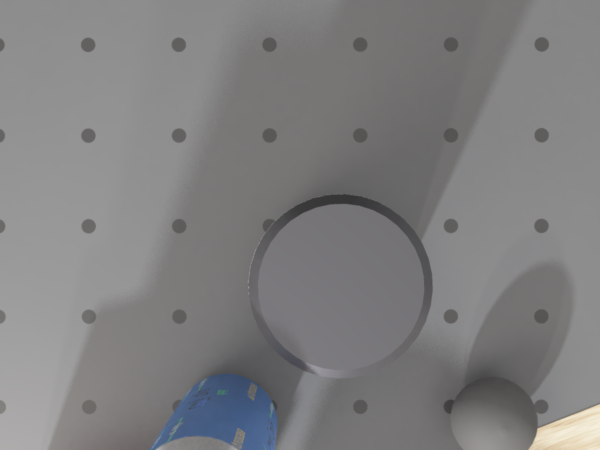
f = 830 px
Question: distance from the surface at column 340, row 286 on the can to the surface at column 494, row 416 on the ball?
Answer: It's about 123 mm.

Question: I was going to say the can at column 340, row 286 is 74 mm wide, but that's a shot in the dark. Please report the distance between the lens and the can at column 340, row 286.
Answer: About 329 mm.

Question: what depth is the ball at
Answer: It's roughly 398 mm from the lens.

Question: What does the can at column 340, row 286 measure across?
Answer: It measures about 73 mm.

